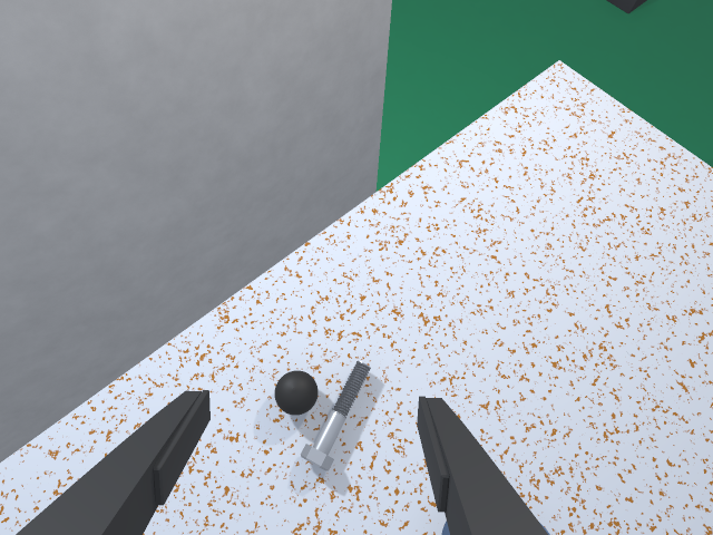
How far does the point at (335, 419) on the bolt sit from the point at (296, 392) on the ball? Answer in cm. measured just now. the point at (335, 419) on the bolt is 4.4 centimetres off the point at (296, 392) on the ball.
4.4 centimetres
